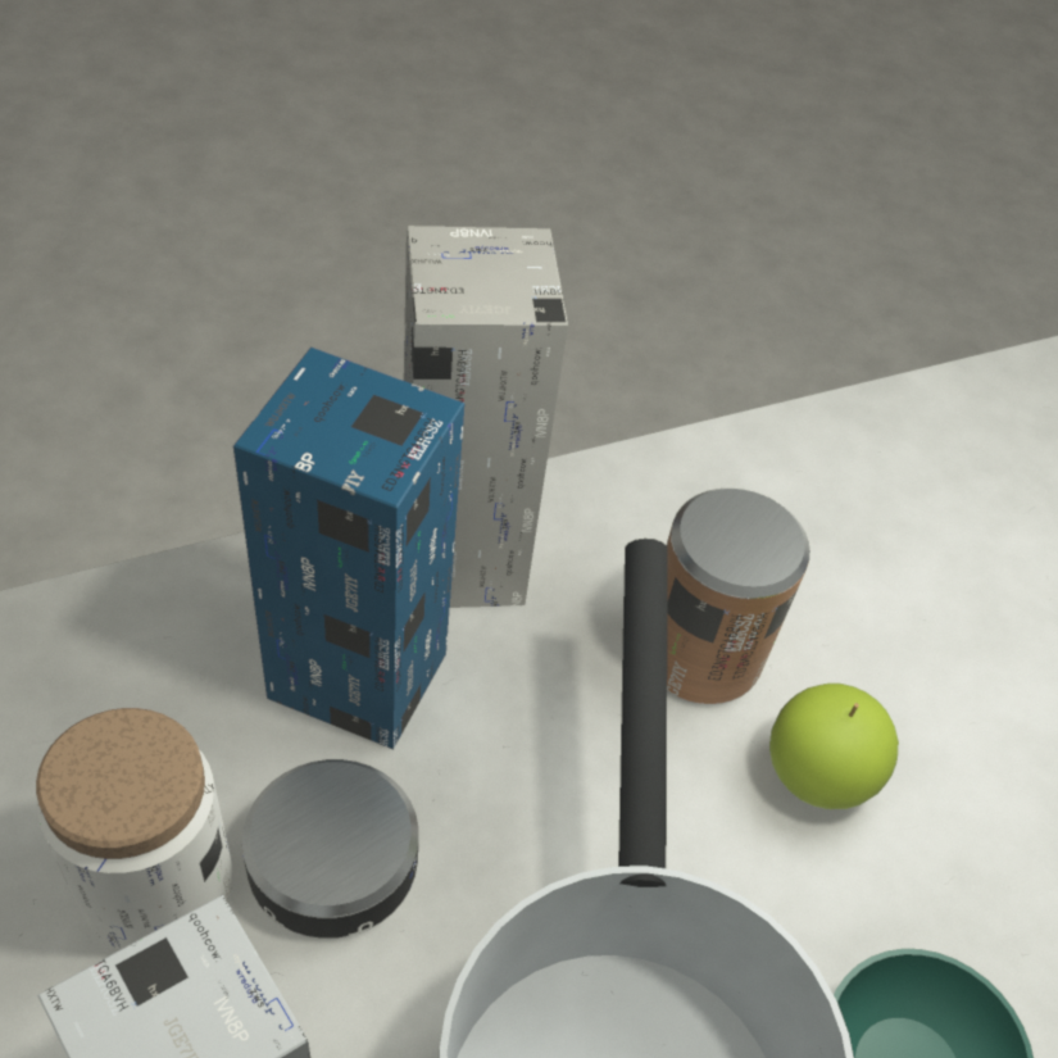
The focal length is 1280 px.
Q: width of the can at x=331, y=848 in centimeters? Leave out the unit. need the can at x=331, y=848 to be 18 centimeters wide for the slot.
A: 8
